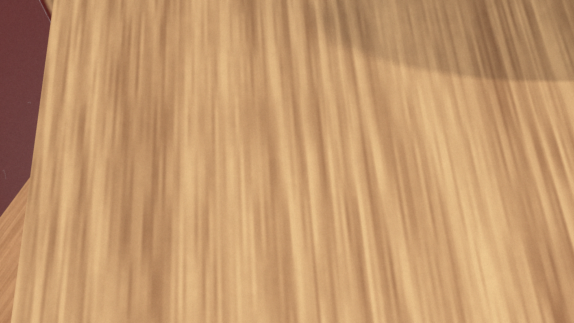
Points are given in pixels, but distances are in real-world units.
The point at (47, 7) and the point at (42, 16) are 13.8 cm apart.
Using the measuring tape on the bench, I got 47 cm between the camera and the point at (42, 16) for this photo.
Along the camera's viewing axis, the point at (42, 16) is 47 cm out.
